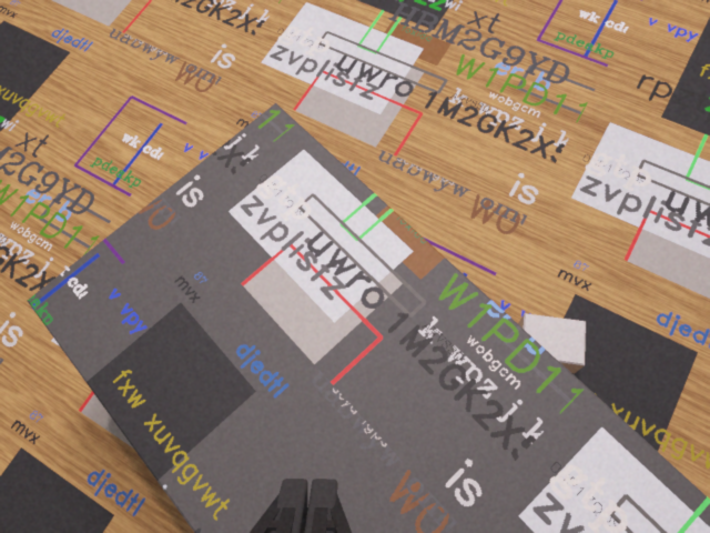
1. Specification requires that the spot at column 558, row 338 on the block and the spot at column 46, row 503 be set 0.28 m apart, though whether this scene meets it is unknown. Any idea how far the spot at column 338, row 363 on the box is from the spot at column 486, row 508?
0.07 m
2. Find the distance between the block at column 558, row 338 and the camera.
0.286 m.
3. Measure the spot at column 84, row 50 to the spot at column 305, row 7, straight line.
I get 0.153 m.
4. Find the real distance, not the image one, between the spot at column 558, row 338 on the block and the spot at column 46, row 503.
0.266 m or so.
